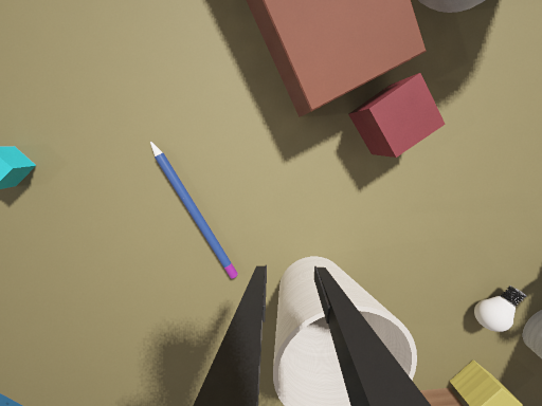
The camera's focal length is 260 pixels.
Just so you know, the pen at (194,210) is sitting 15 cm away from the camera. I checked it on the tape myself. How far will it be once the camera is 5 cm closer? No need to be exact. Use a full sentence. That comes to 10 cm.
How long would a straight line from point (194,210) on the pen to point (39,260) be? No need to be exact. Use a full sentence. The Euclidean distance from point (194,210) on the pen to point (39,260) measures 10 cm.
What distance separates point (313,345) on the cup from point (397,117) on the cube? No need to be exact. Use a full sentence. Measured point to point, point (313,345) on the cup and point (397,117) on the cube are 13 cm apart.
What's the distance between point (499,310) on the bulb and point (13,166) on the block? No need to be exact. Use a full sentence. The segment joining point (499,310) on the bulb and point (13,166) on the block has a length of 29 cm.
